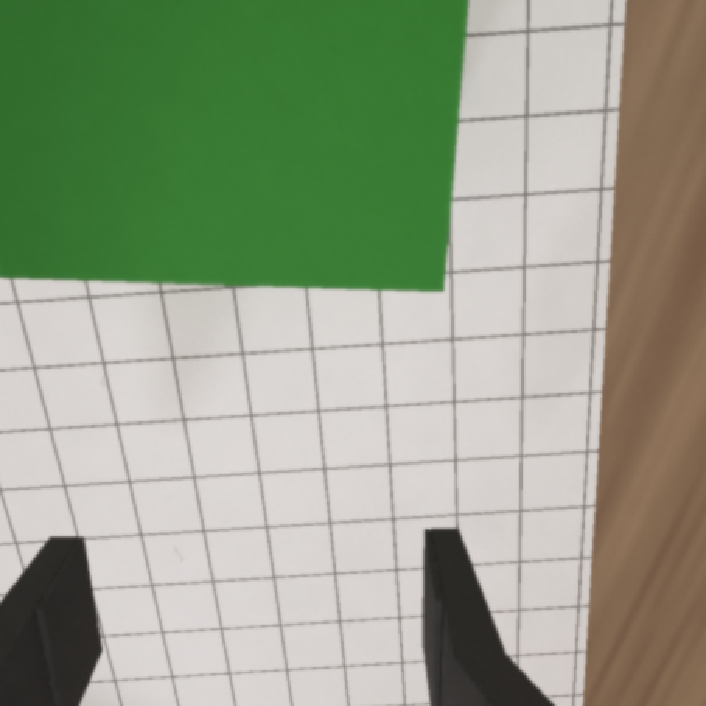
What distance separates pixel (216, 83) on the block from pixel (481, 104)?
0.051 metres
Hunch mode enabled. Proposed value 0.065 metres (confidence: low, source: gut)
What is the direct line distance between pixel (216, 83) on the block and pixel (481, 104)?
0.051 metres
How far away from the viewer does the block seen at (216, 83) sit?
0.061 metres
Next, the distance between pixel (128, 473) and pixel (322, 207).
0.077 metres
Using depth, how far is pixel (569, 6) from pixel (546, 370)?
0.053 metres
